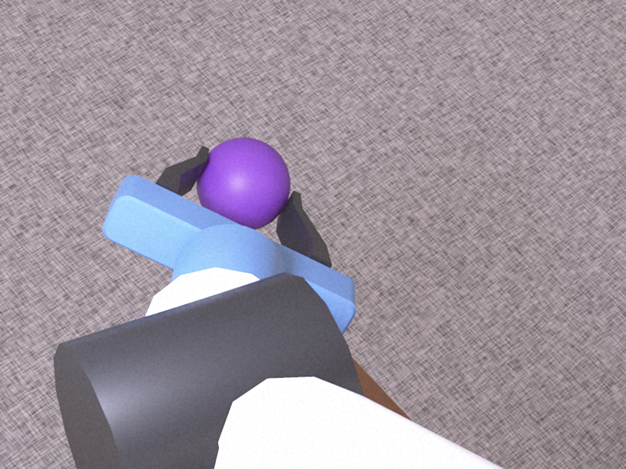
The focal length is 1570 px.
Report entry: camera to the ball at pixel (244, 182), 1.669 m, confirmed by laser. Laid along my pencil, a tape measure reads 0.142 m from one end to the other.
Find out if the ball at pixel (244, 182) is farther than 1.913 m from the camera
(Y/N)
N
